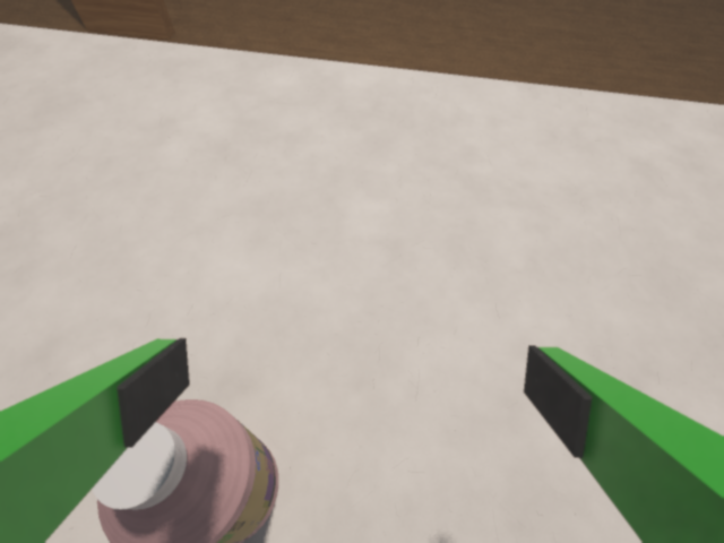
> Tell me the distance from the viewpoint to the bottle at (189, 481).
16.1 centimeters
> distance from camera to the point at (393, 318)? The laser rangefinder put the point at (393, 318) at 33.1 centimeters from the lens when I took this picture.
33.1 centimeters
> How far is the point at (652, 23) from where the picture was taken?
188.5 centimeters
